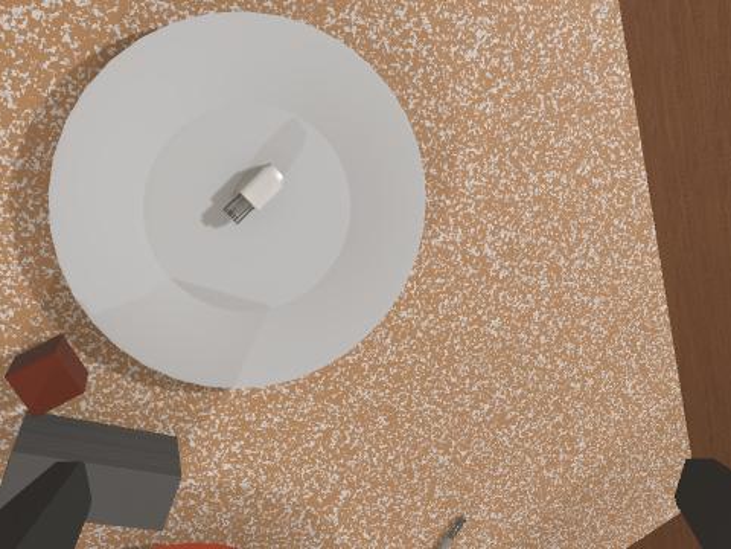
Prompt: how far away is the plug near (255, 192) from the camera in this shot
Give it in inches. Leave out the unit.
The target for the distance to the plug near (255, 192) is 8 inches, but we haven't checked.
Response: 13.7

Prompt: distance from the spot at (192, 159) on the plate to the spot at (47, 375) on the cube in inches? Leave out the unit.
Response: 5.9

